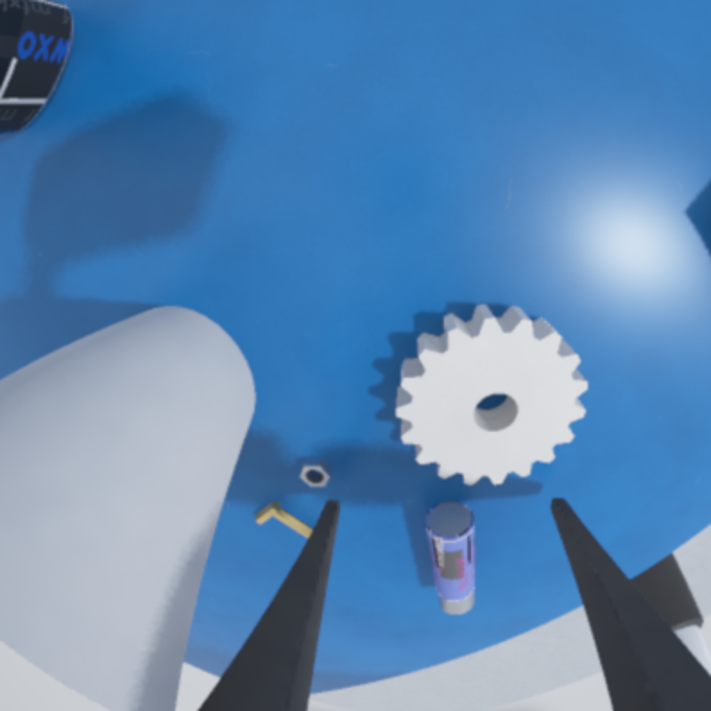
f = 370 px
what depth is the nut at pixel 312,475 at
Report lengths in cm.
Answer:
13.1
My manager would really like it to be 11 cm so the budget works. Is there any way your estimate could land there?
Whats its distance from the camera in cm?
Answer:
13.1
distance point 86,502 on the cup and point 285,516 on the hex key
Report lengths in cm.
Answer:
10.8
